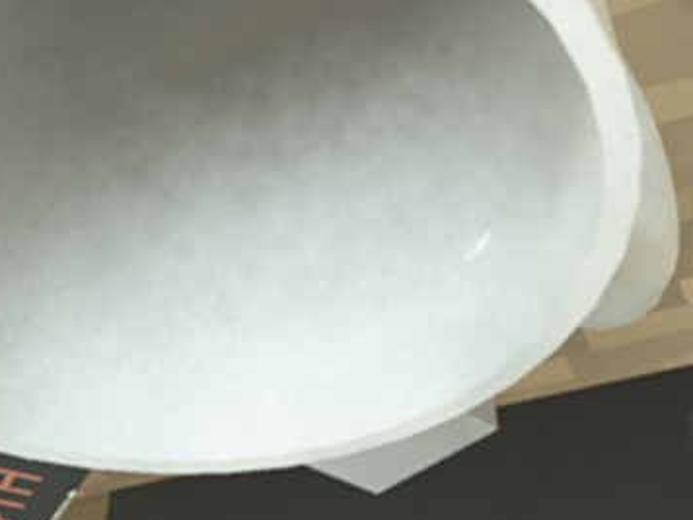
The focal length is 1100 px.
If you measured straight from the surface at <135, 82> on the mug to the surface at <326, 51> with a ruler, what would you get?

About 1.2 inches

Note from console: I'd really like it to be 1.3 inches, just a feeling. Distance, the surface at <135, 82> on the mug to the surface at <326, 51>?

About 1.2 inches

